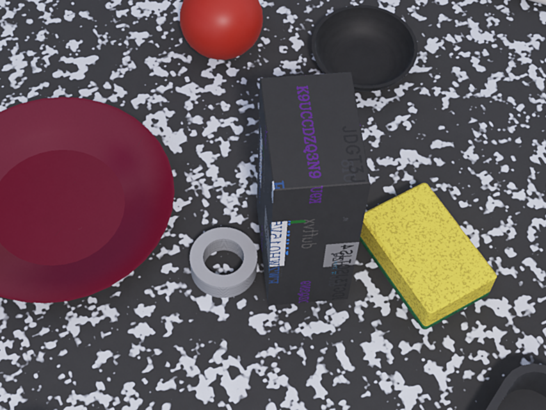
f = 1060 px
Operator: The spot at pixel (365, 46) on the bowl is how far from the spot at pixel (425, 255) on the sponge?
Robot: ~23.2 cm
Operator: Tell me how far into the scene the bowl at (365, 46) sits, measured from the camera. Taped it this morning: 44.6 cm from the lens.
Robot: The depth is 44.6 cm.
